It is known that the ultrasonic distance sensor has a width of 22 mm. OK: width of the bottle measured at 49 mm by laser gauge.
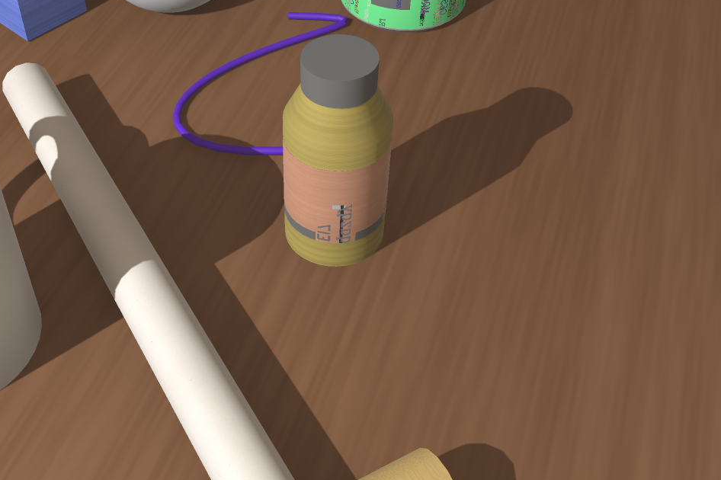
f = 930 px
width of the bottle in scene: 49 mm
